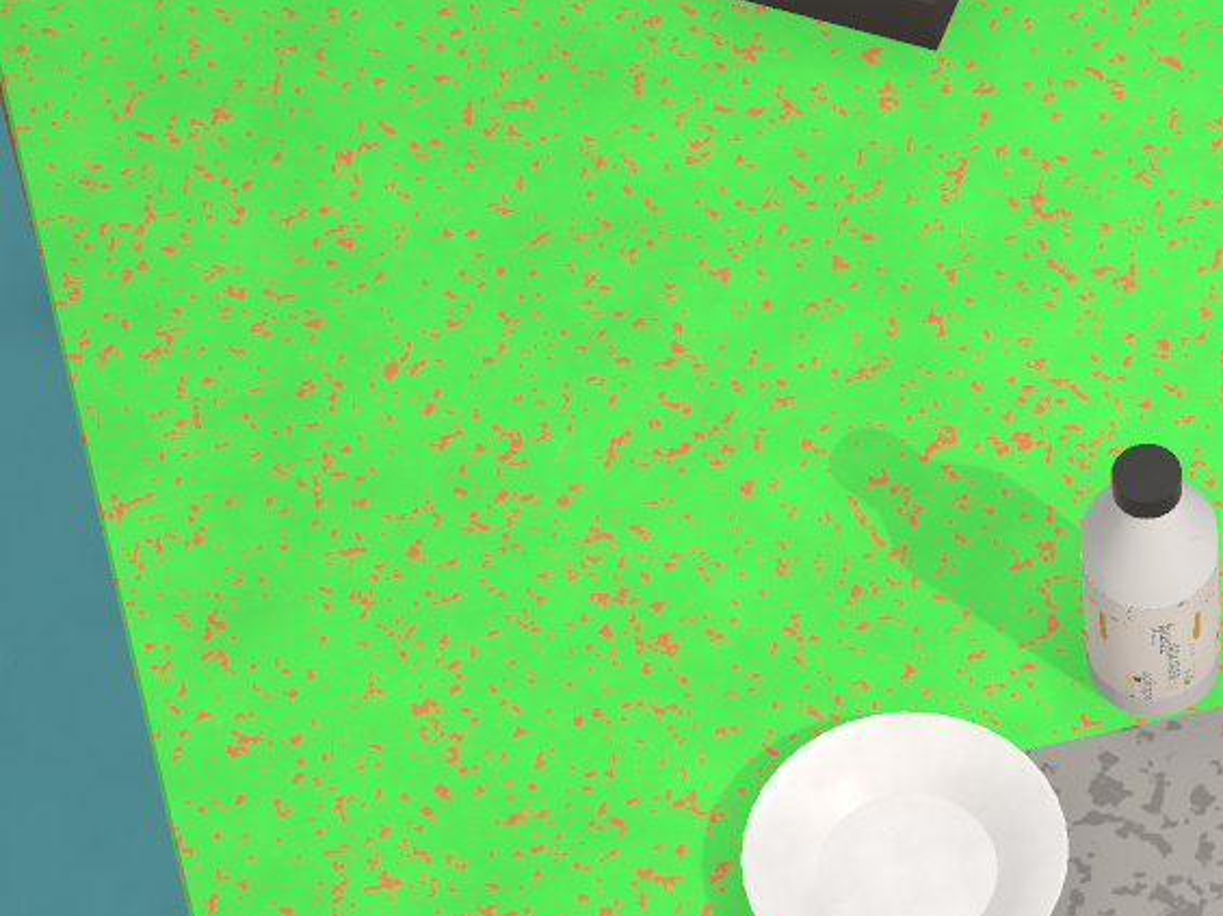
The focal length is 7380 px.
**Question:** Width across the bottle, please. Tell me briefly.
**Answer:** I'd estimate 0.06 metres.

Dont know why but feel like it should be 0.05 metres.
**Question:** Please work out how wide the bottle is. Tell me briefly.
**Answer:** About 0.06 metres across.

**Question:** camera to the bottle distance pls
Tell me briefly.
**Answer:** It's roughly 3.16 metres from the lens.

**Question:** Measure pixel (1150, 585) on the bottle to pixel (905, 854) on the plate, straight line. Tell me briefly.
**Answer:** About 0.17 metres.

